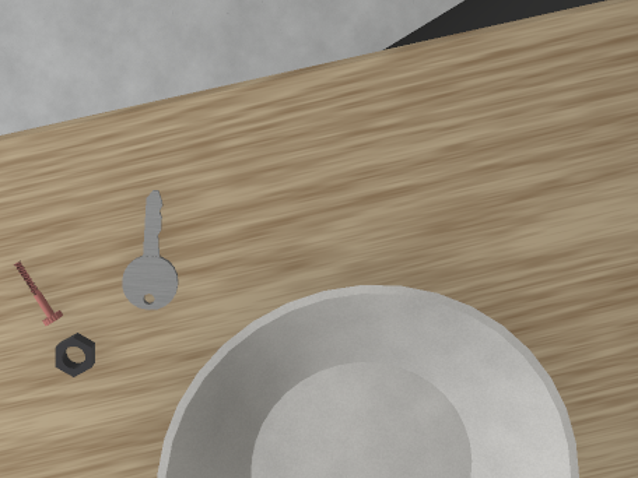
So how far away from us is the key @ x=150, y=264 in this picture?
25.1 centimeters
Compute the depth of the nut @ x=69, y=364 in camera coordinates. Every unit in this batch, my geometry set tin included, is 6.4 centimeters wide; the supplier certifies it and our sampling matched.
25.3 centimeters
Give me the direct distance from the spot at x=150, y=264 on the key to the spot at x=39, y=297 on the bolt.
4.1 centimeters
